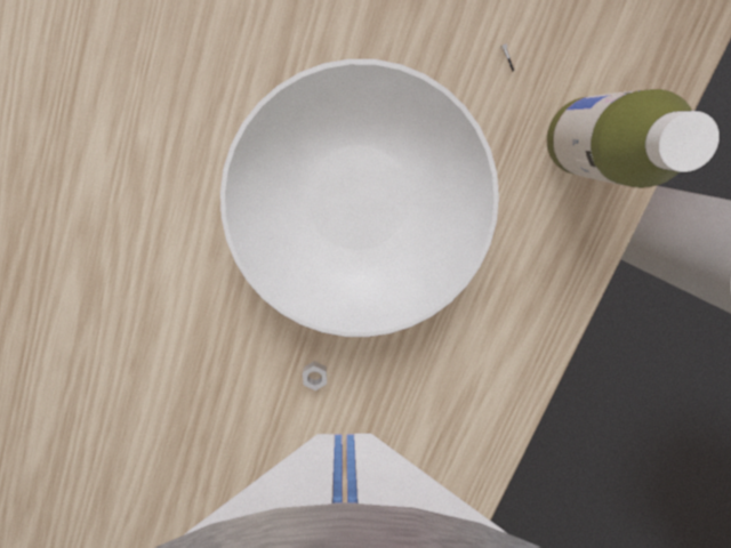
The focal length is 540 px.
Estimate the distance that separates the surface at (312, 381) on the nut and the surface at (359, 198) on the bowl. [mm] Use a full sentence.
The straight-line distance between the surface at (312, 381) on the nut and the surface at (359, 198) on the bowl is 158 mm.
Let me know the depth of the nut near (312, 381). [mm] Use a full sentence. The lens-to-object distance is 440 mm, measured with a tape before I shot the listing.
The distance between the lens and the nut near (312, 381) is 440 mm.
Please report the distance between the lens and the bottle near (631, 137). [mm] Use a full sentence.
The distance from the camera to the bottle near (631, 137) is 301 mm.
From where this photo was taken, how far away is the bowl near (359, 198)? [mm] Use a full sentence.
The distance between the lens and the bowl near (359, 198) is 402 mm.
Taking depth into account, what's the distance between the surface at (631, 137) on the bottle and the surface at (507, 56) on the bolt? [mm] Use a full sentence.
The 3D distance between the surface at (631, 137) on the bottle and the surface at (507, 56) on the bolt comes to 119 mm.
